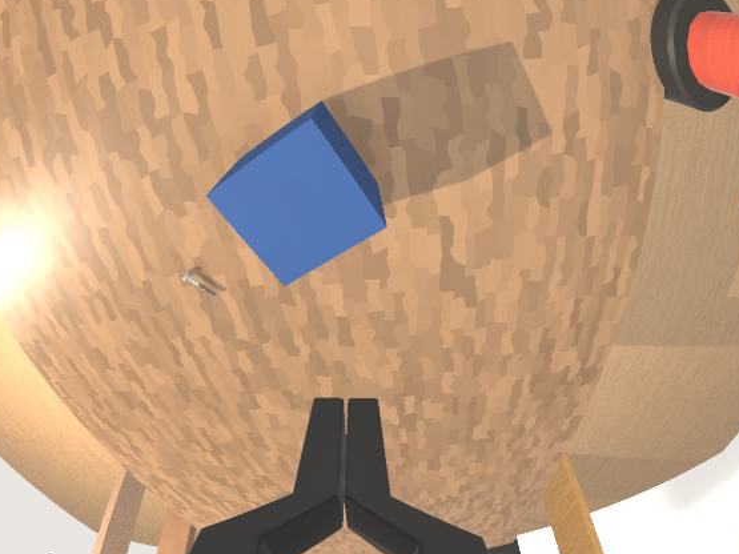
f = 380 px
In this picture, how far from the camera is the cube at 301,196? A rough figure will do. 16 cm.
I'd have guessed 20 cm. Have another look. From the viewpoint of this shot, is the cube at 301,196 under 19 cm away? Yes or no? Yes.
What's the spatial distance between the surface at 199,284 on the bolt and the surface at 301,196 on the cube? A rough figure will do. 13 cm.
